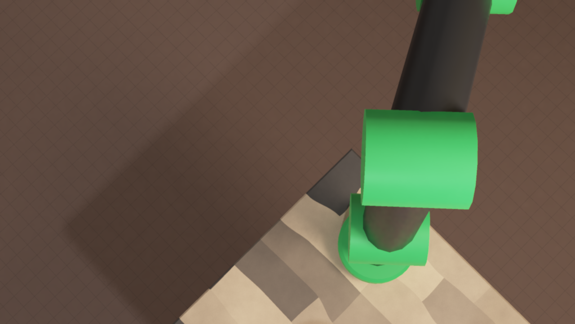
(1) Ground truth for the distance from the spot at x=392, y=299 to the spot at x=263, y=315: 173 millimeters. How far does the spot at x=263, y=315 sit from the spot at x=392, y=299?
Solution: It's 173 millimeters.
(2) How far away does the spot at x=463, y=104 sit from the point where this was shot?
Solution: 727 millimeters from the camera.
